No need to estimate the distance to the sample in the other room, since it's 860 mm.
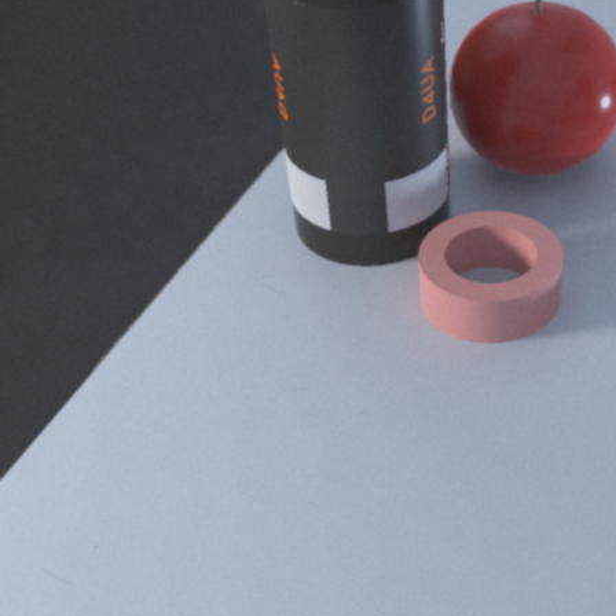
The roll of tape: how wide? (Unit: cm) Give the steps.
Distance ≈ 41.5 cm
Endpoints: (420, 277), (561, 277)
Apparent size = 561 - 420 = 141 px
Focal length ≈ 1220 px
Physical size = distance × apparent size / focal length = 41.5 × 141 / 1220 = 4.8 cm
